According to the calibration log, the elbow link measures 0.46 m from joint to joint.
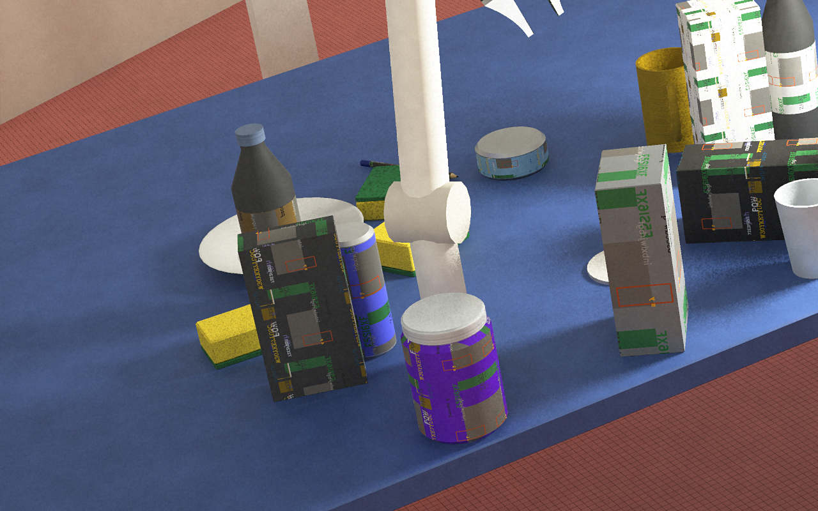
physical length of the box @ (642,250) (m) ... 0.2
